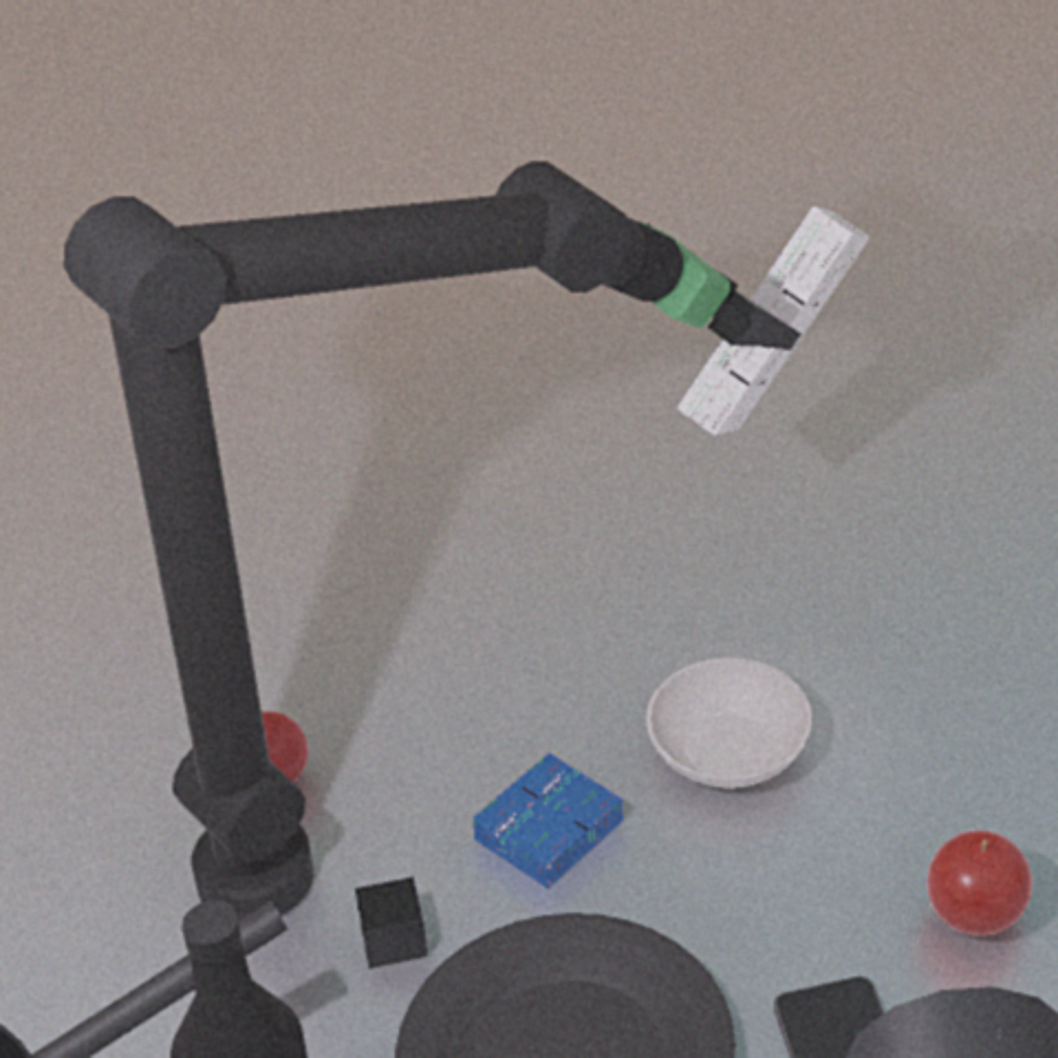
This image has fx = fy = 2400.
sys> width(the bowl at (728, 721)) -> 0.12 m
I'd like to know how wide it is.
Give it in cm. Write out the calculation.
True span = 12.0 cm (given)
There's nothing to calculate: the width is 12.0 cm.
